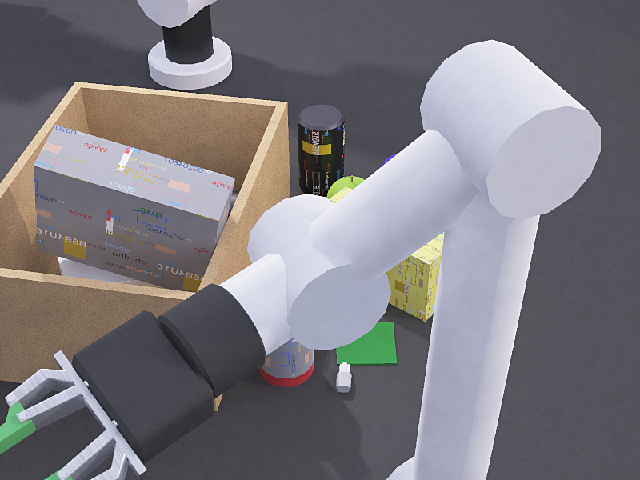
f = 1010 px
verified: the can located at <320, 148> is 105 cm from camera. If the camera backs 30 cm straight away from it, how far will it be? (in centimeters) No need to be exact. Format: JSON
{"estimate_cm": 135}
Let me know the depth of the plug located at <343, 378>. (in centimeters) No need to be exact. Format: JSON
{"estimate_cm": 87}
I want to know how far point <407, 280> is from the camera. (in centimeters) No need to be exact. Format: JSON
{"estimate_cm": 93}
